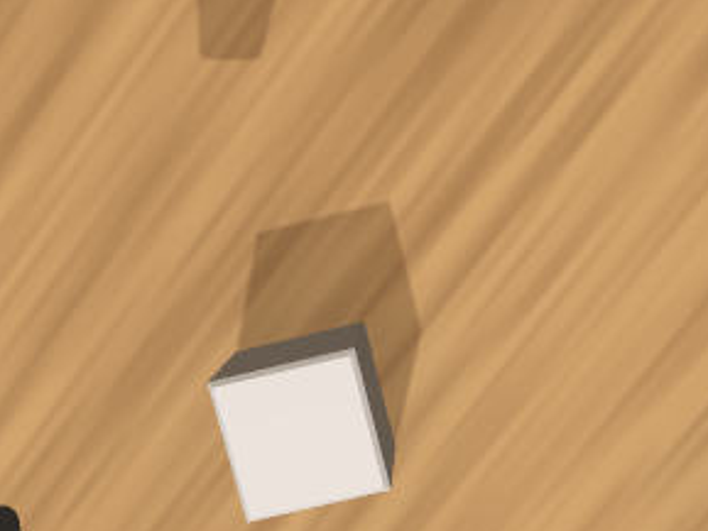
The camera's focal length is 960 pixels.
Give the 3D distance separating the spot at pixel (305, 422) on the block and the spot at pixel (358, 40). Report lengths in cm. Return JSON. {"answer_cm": 6.7}
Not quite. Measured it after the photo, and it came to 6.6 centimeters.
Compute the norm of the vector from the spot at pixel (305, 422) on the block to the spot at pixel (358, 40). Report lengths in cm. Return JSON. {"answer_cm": 6.6}
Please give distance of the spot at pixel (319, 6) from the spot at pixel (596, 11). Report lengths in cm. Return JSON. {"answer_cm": 4.8}
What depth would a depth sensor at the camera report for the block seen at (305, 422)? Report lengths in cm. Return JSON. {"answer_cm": 15.2}
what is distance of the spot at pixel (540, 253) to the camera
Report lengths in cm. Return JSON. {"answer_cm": 16.9}
